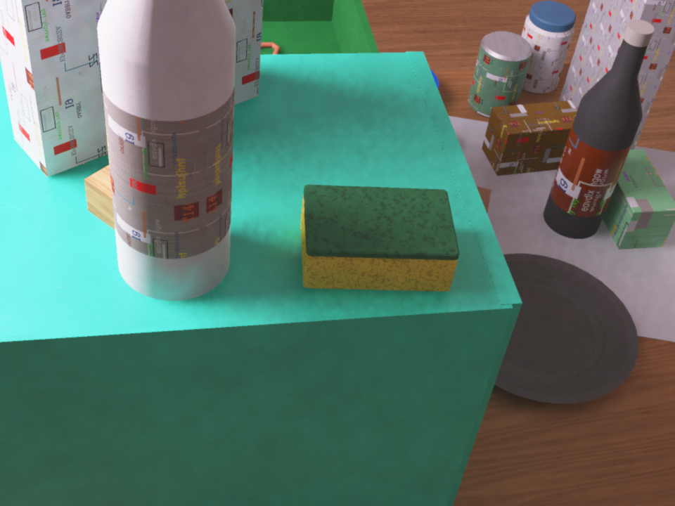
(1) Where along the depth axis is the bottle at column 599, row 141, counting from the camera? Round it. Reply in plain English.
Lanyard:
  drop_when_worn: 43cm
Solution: I'd estimate 119cm.
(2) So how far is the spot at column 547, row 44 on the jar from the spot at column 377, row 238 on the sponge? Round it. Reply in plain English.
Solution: The distance is about 90cm.
